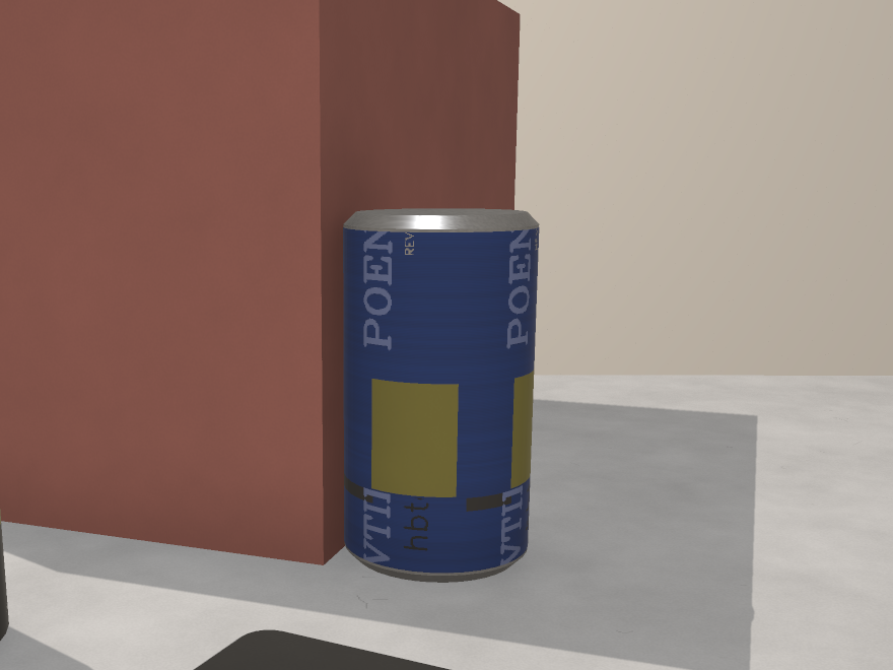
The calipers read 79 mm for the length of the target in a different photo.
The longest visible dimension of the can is 122 mm.
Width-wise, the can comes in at 63 mm.
